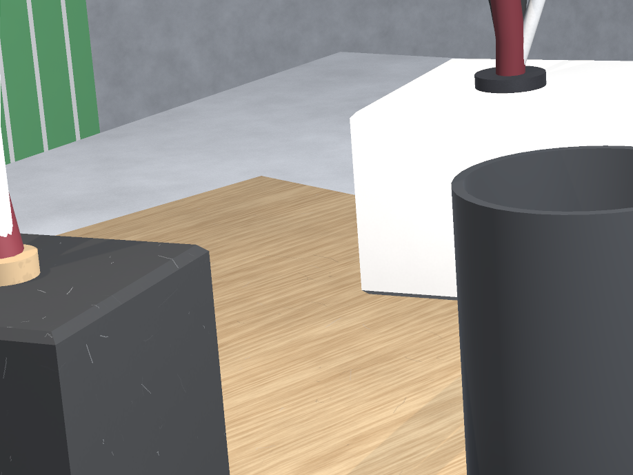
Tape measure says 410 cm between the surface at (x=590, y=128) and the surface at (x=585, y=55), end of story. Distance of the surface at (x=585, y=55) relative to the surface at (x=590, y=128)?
410 cm
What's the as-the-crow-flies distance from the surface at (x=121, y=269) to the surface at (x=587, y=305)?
11.9 cm
